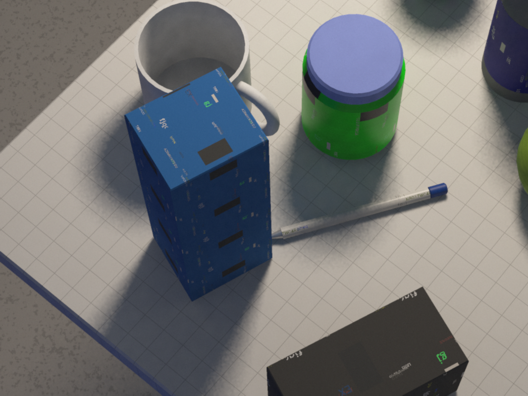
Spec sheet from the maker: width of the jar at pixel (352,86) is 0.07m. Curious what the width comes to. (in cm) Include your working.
Real size ≈ 7.0 cm (from the question)
No estimate is needed, so the answer is 7.0 cm.
